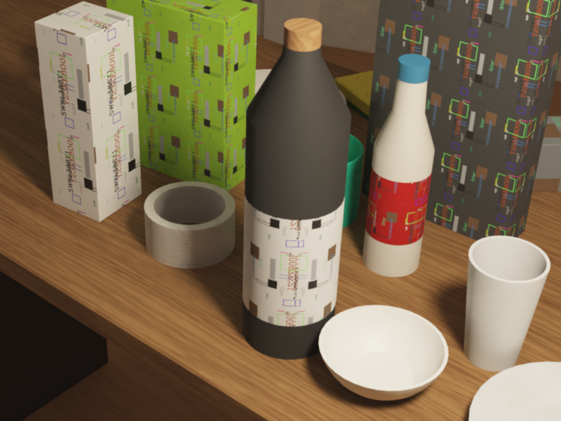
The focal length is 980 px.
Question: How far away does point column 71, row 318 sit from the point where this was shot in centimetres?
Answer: Around 213.3 cm.

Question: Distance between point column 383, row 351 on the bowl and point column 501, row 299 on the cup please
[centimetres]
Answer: Around 12.8 cm.

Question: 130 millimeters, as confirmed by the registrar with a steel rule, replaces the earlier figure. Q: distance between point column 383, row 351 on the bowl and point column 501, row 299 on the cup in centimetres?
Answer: 13 cm.

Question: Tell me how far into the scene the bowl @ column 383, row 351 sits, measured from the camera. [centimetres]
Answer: Around 93.1 cm.

